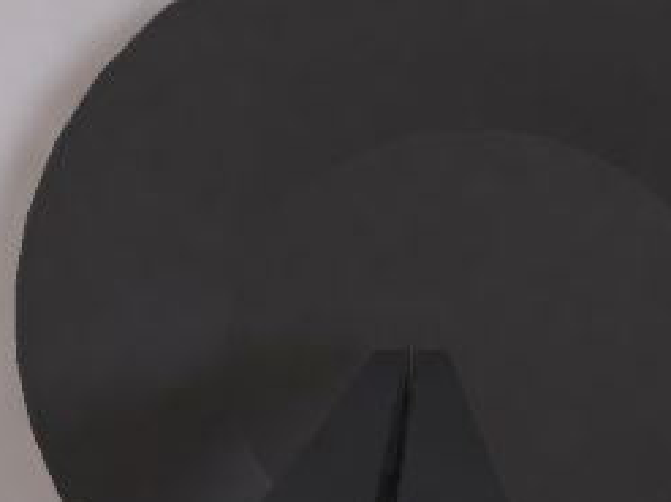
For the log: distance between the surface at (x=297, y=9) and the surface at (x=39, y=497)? 11.5 centimeters
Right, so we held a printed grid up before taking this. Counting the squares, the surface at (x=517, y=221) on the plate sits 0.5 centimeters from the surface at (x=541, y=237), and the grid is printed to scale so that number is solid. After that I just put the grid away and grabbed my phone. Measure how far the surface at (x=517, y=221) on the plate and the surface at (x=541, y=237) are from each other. 0.5 centimeters
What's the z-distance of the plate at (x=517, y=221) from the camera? 14.7 centimeters
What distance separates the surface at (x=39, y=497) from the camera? 19.1 centimeters
